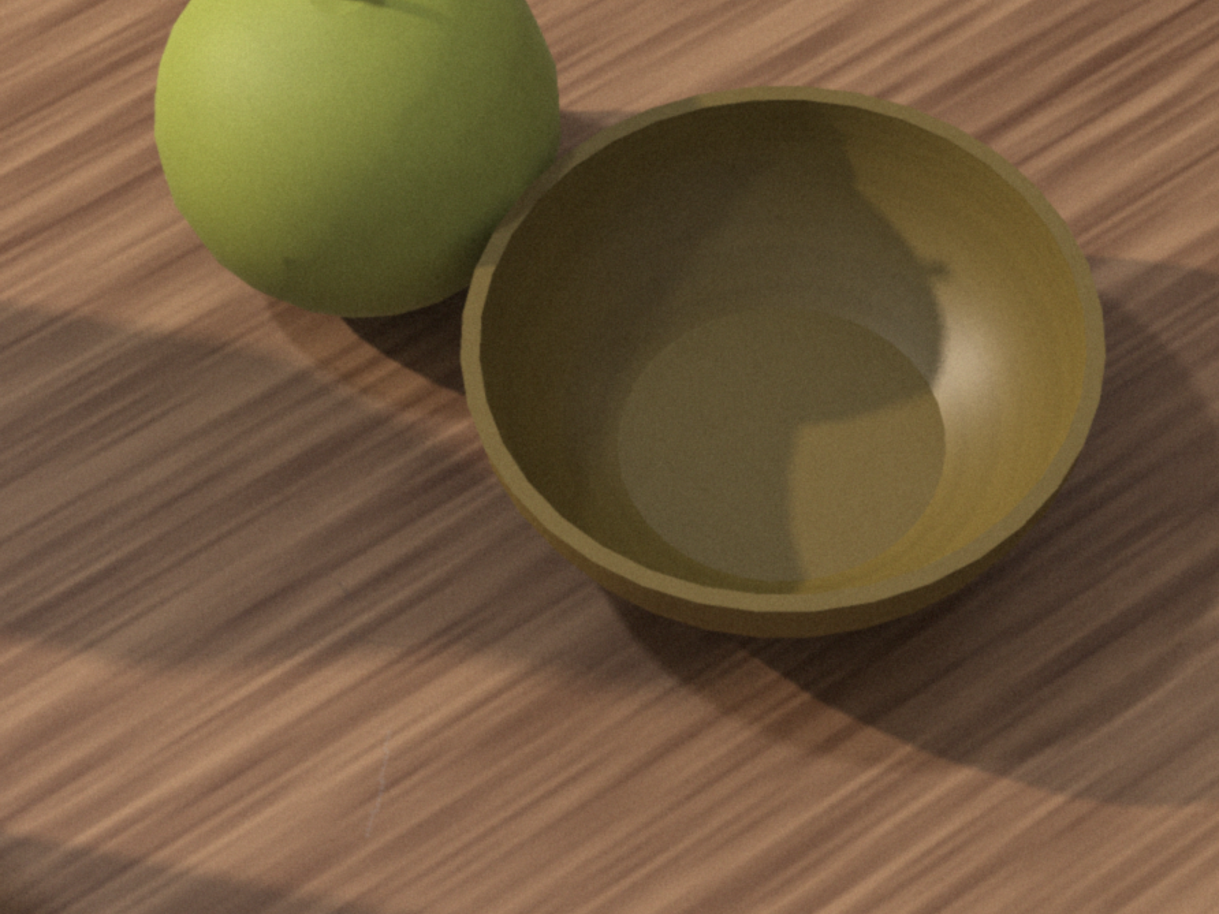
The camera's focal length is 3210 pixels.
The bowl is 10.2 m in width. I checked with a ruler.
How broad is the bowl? That 10.2 m doesn't fit this picture. I'd estimate 10.2 centimetres.
